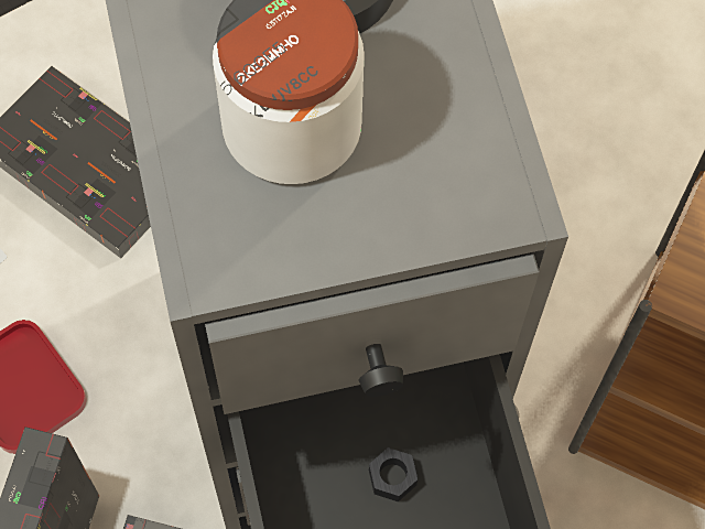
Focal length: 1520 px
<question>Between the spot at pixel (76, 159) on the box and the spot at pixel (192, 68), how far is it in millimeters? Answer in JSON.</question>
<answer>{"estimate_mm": 652}</answer>
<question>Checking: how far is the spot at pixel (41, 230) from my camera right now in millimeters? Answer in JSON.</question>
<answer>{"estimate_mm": 1539}</answer>
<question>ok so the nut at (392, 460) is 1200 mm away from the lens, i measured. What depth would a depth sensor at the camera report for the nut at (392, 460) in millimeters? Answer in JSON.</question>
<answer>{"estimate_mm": 1200}</answer>
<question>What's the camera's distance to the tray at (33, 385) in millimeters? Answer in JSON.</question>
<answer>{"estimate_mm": 1587}</answer>
